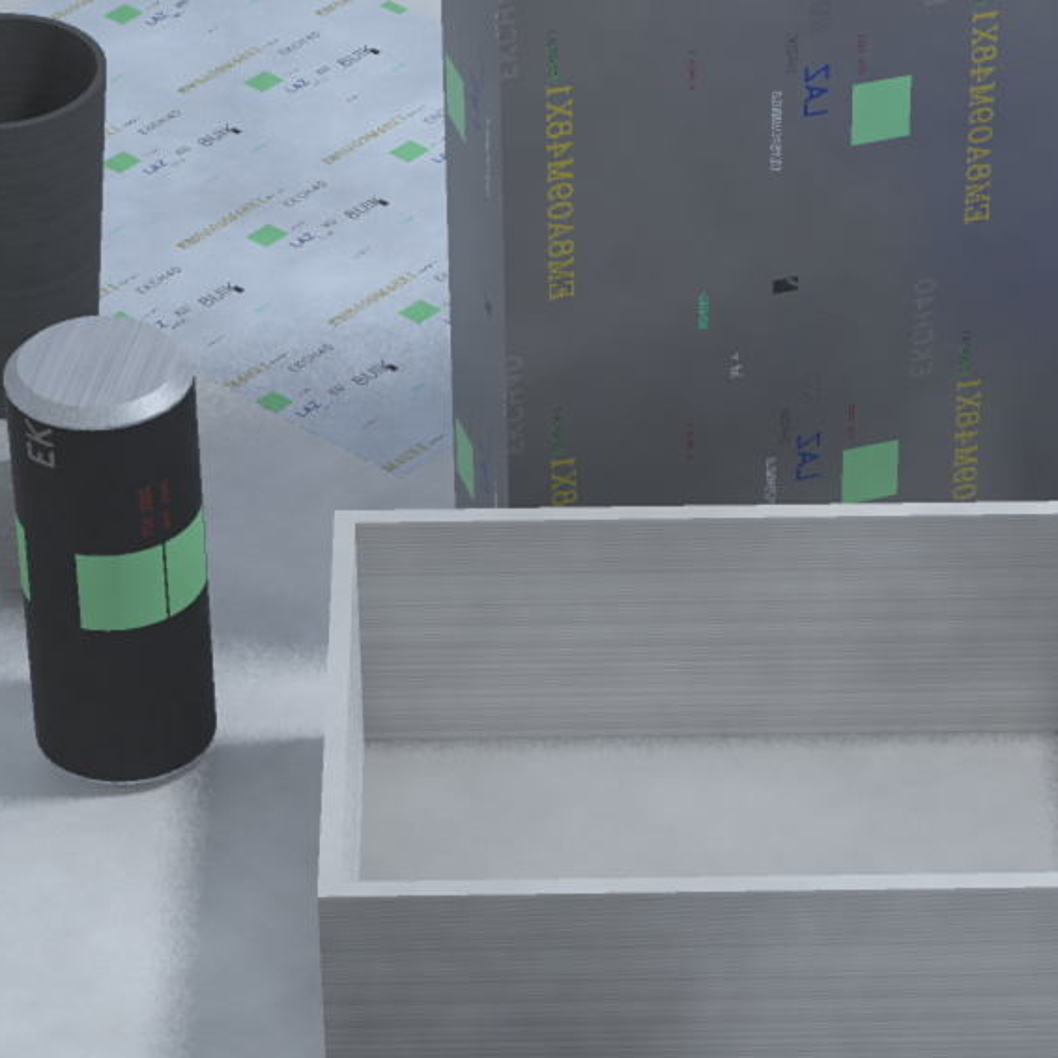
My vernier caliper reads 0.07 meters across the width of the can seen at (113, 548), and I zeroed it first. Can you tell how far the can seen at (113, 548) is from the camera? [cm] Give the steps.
True size = 7.0 cm (your figure)
Opposite edges: (19, 559), (203, 542)
Apparent size = √((203 - 19)² + (559 - 542)²) = 185 px
Focal length ≈ 5310 px
Depth = focal length × true size / apparent size = 5310 × 7.0 / 185 = 200.9 cm
